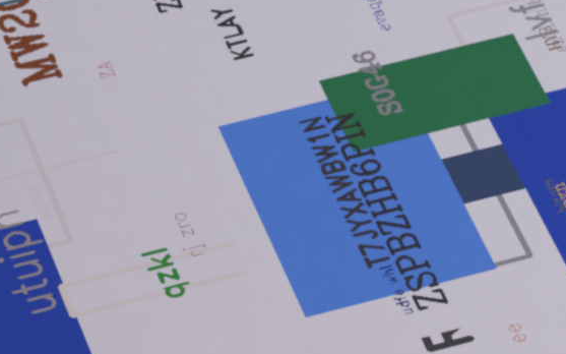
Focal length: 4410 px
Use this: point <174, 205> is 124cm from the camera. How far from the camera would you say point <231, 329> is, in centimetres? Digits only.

120

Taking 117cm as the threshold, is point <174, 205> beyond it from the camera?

yes

